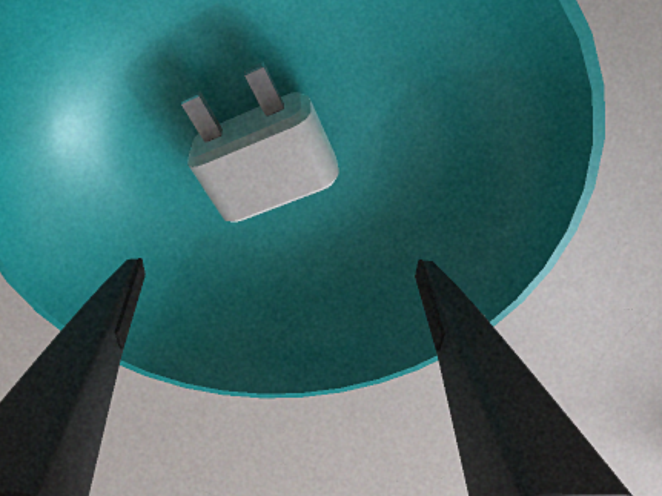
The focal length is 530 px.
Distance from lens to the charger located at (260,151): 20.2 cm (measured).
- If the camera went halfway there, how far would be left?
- 10.1 cm
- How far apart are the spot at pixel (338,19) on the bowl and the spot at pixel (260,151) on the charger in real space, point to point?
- 5.8 cm
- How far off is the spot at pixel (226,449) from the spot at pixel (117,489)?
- 11.2 cm
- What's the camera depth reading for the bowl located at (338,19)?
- 19.8 cm
